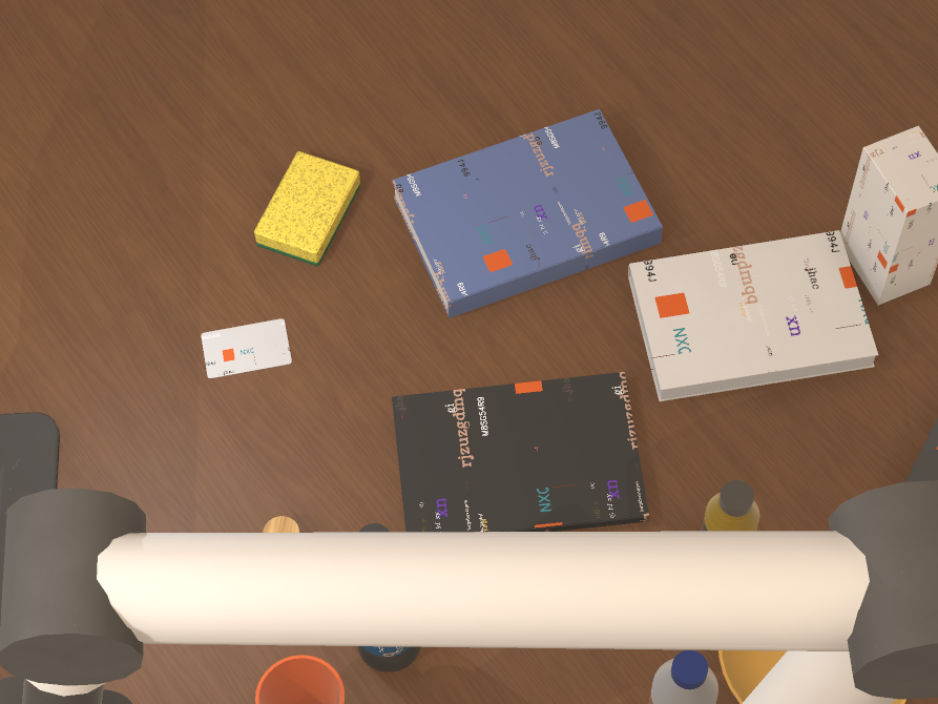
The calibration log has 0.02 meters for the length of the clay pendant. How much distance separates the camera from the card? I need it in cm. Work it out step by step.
Actual span ≈ 8.5 cm
Endpoints: (204, 356), (287, 341)
Span in pixels = √((287 - 204)² + (356 - 341)²) = 84 px
Focal length ≈ 1980 px
Depth = focal length · actual span / span in pixels = 1980 · 8.5 / 84 = 200.4 cm
